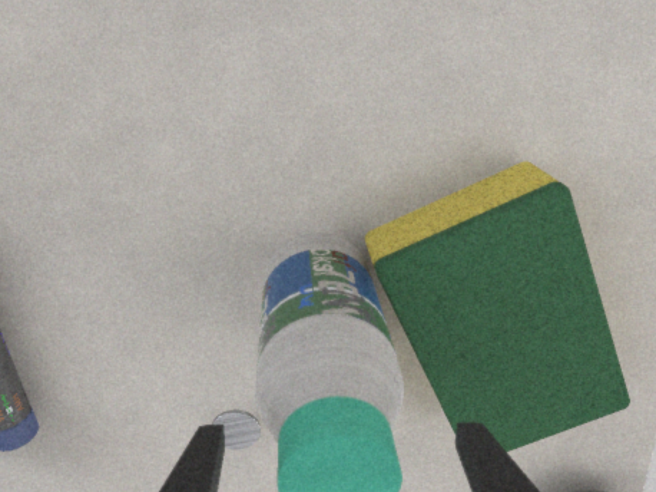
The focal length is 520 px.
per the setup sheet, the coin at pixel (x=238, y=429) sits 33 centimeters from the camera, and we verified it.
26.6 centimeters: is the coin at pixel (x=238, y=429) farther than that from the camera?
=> yes
